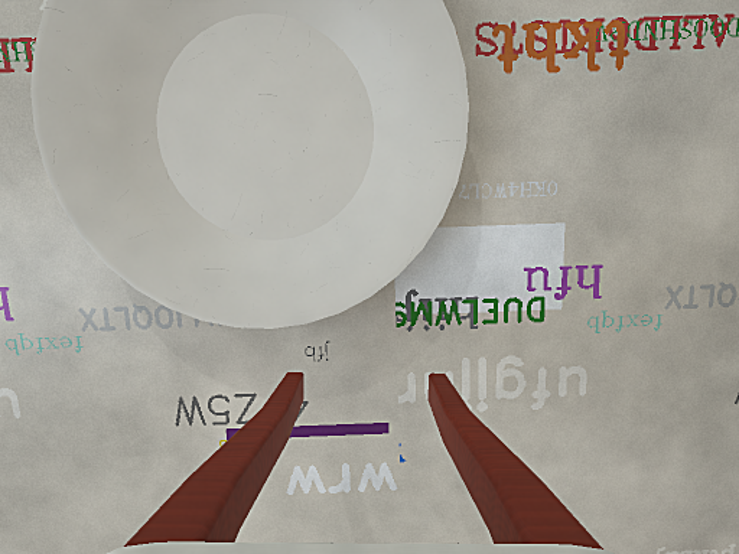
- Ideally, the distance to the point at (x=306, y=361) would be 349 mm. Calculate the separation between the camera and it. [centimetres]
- The scene depth at the point at (x=306, y=361) is 18 cm.
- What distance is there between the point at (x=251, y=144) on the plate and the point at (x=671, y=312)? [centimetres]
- Measured in 3D, the distance from the point at (x=251, y=144) on the plate to the point at (x=671, y=312) is 22.7 cm.
